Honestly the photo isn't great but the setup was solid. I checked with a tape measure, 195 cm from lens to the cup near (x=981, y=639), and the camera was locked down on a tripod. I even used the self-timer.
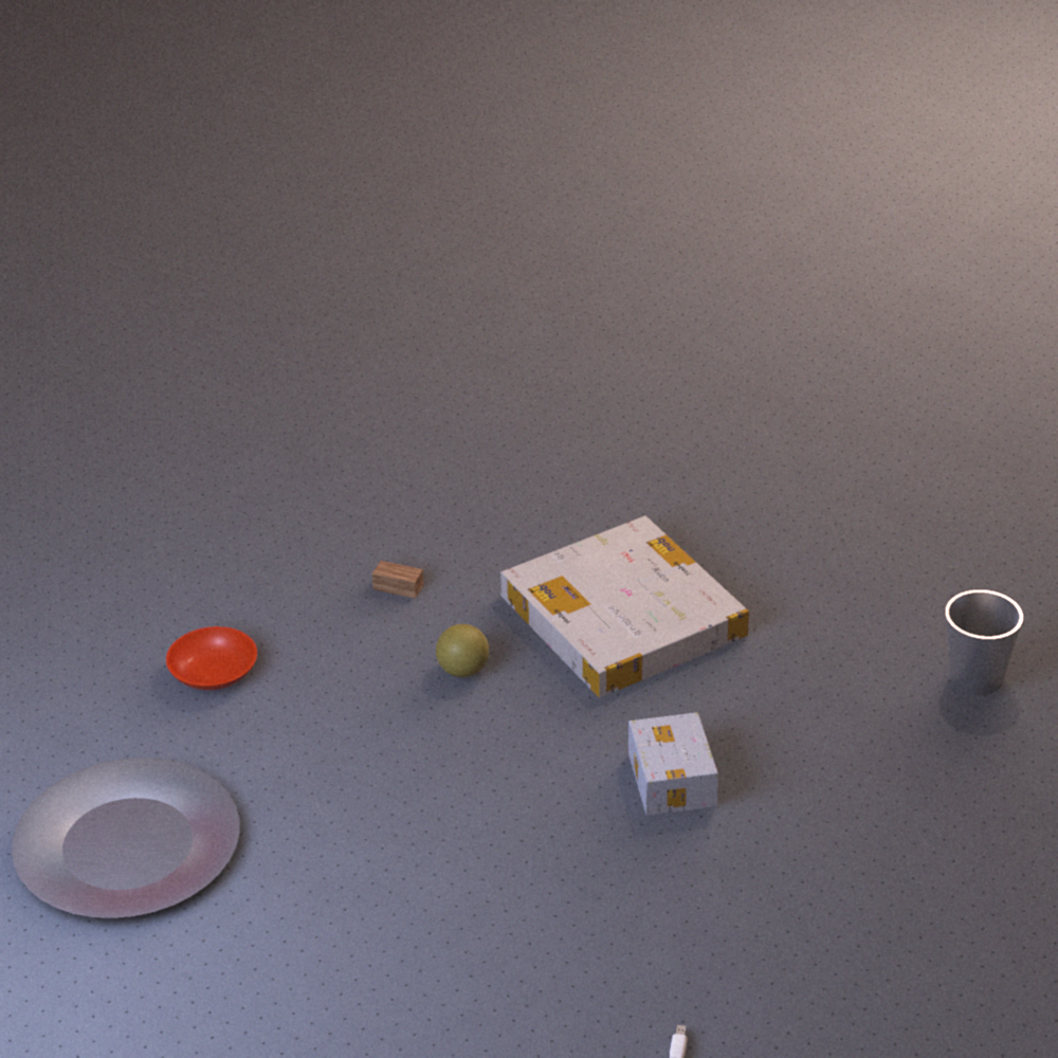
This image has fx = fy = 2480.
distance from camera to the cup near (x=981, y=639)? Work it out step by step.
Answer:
Depth = 195.0 cm, as given
There's nothing to calculate: the depth is 195.0 cm.
